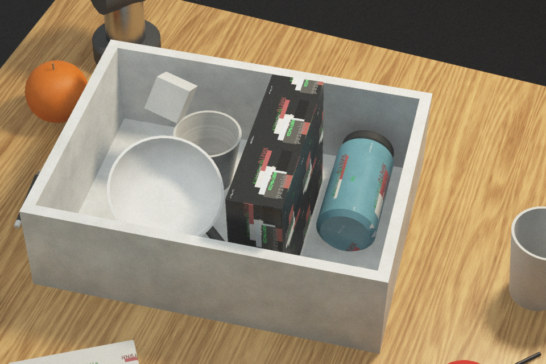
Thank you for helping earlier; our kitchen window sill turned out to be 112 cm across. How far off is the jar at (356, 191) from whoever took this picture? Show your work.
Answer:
Physical size: about 6.8 cm
Edges: (328, 183), (385, 197)
Size in the image = sqrt((385 - 328)^2 + (197 - 183)^2) = 59 px
Focal length: about 1250 px
Distance from the camera = focal length * physical size / size in the image = 1250 * 6.8 / 59 = 144.1 cm
